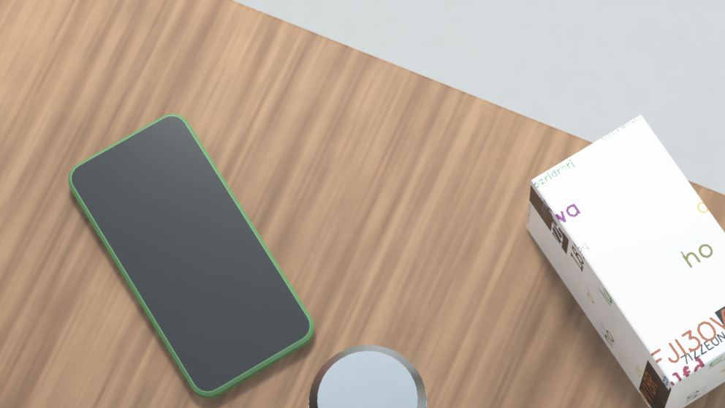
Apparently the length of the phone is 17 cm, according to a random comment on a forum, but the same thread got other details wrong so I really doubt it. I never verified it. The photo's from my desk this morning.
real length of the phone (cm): 14.6
